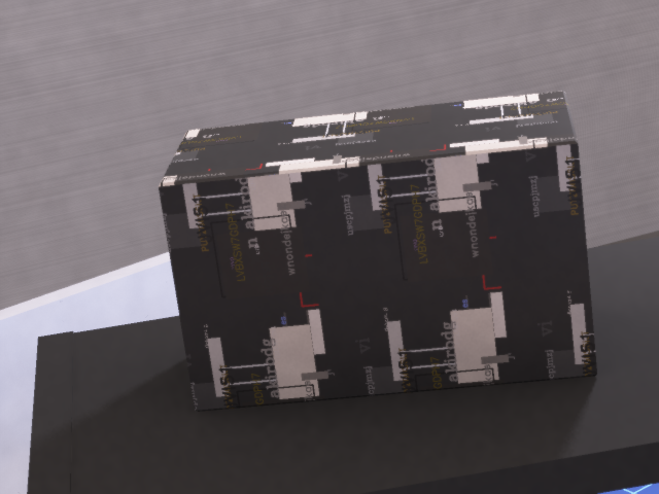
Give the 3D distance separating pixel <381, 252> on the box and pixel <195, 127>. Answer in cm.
308.7 centimeters

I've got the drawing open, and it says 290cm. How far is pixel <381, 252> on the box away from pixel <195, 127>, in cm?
290 centimeters

